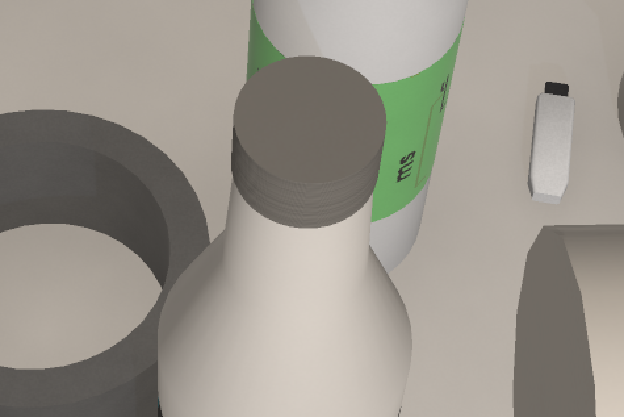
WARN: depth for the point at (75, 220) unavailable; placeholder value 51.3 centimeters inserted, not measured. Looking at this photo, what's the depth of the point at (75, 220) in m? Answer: approx. 0.629 m
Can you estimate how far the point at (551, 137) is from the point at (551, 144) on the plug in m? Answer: approx. 0.003 m
